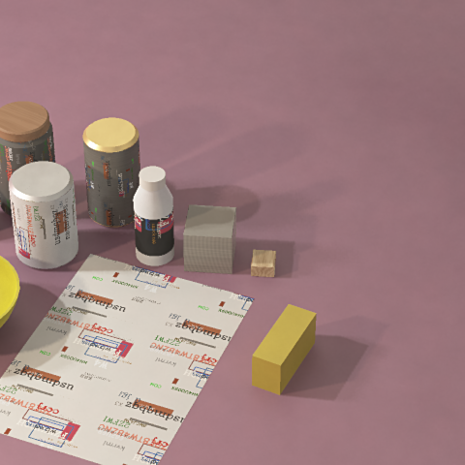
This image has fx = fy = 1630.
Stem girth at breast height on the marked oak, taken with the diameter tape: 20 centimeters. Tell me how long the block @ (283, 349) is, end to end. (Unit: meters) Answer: 0.1 m.
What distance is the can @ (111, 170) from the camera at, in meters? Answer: 1.92 m.
